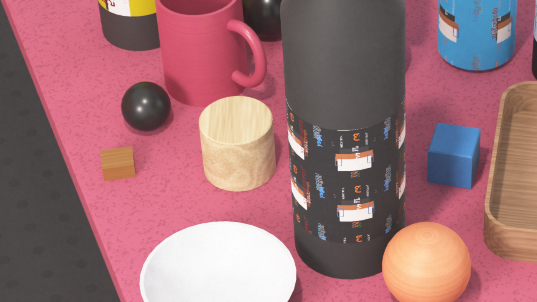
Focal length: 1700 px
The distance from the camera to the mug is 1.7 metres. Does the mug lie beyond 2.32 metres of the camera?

no

